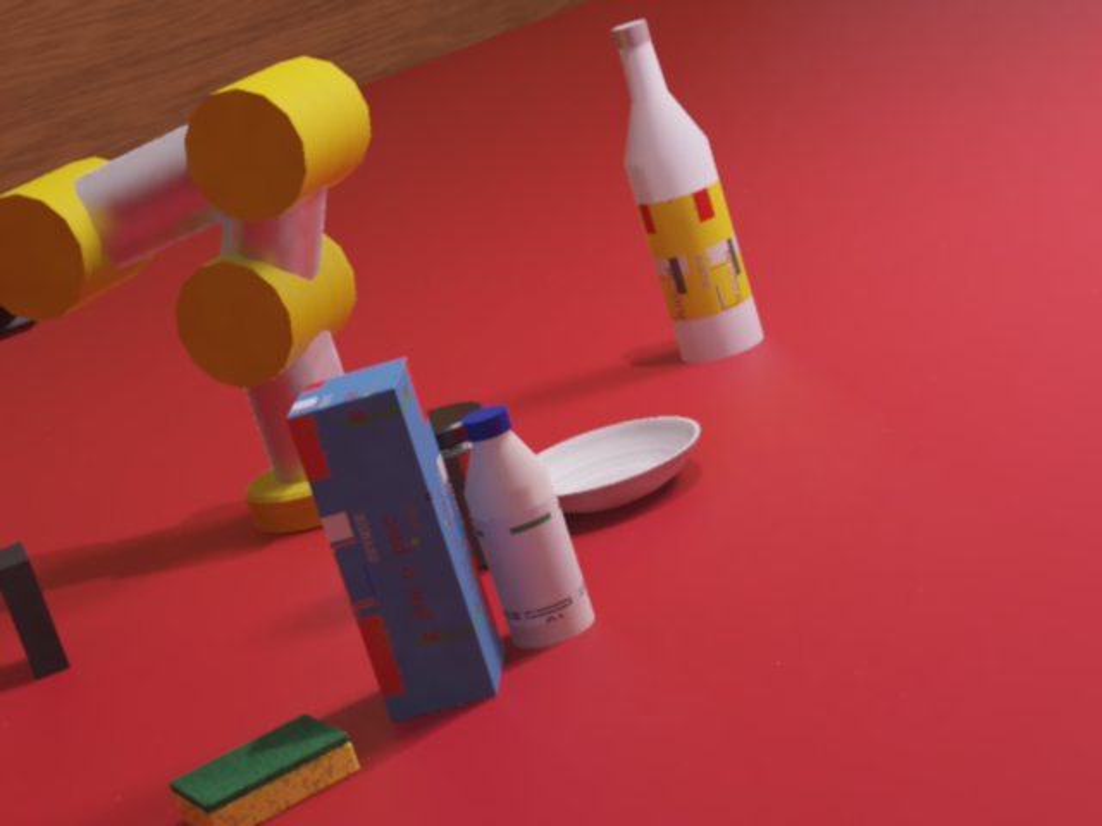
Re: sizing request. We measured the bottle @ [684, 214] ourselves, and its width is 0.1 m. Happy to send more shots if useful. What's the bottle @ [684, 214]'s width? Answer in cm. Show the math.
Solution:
Actual size ≈ 10.0 cm (from the question)
No estimate is needed, so the answer is 10.0 cm.
